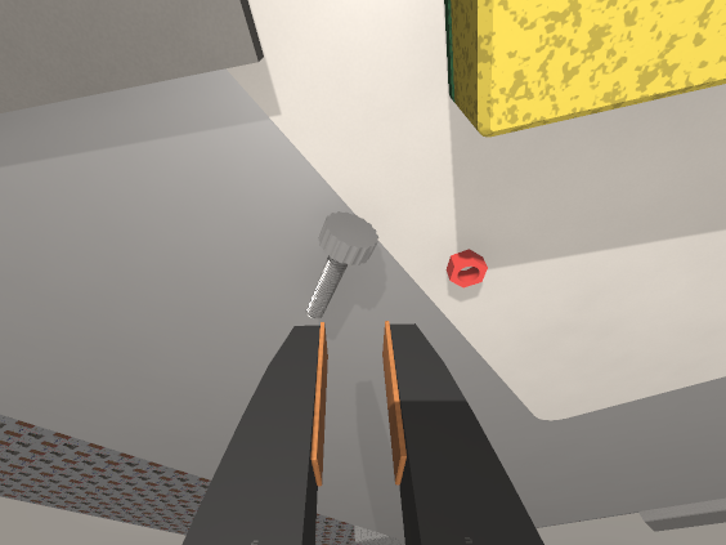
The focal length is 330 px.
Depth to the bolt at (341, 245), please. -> 10.5 cm
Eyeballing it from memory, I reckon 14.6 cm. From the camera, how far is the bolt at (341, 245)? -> 10.5 cm
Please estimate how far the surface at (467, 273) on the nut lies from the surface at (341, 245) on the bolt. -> 5.9 cm
